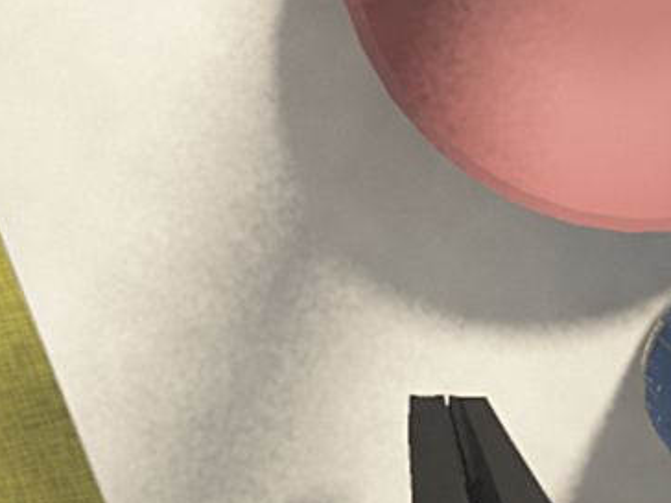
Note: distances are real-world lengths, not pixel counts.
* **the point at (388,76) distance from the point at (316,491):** 13 cm
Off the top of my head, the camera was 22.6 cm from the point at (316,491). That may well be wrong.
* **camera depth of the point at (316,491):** 21.7 cm
